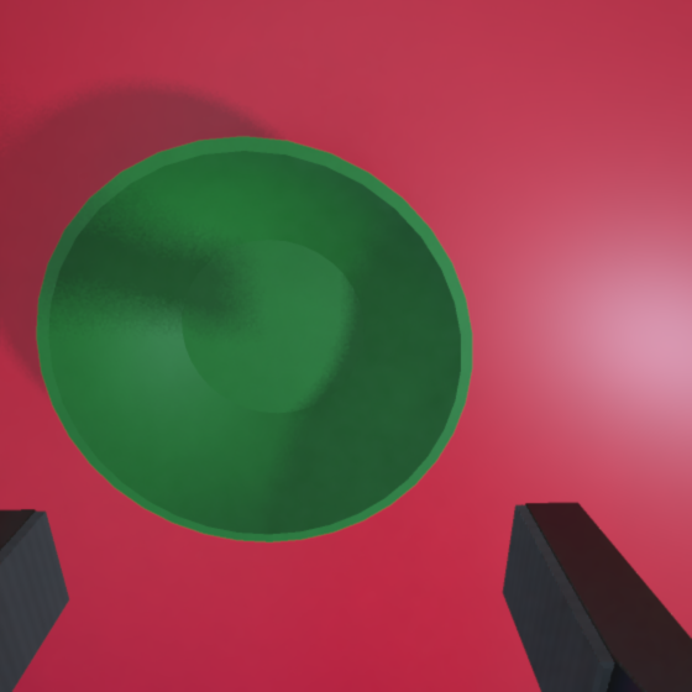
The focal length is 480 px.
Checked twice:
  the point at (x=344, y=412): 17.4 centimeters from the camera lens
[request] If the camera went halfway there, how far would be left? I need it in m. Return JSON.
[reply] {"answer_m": 0.087}
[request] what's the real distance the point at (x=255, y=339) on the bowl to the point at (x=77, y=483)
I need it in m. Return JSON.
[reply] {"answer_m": 0.099}
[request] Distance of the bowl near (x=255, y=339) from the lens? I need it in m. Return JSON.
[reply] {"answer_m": 0.169}
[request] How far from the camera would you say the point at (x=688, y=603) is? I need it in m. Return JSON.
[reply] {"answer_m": 0.222}
